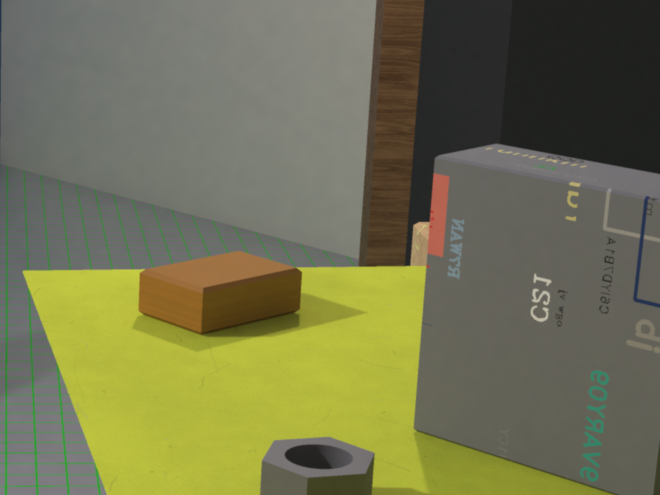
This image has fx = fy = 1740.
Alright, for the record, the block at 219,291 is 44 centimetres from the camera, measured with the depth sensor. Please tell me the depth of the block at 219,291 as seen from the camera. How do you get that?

Depth = 44.0 cm (your figure)
No estimate is needed, so the answer is 44.0 cm.
